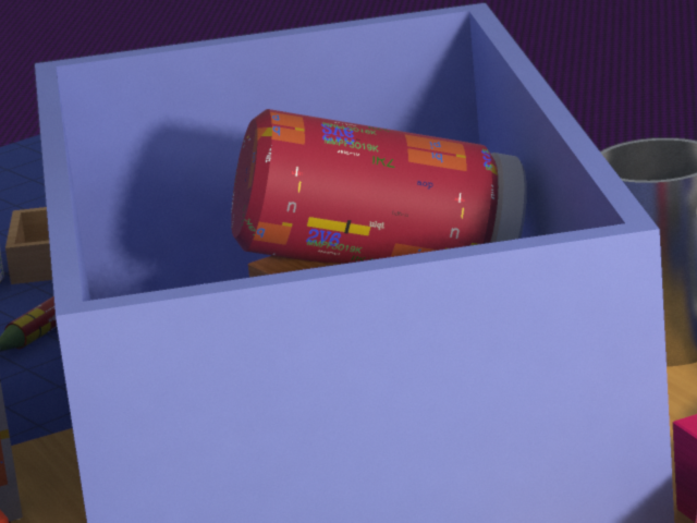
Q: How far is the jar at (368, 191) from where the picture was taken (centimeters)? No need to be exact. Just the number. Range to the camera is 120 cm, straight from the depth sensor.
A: 120
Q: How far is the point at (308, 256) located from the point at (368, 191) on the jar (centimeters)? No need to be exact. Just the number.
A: 5
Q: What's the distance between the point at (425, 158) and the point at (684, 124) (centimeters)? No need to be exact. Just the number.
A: 314
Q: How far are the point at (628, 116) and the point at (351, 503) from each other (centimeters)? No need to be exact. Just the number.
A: 337
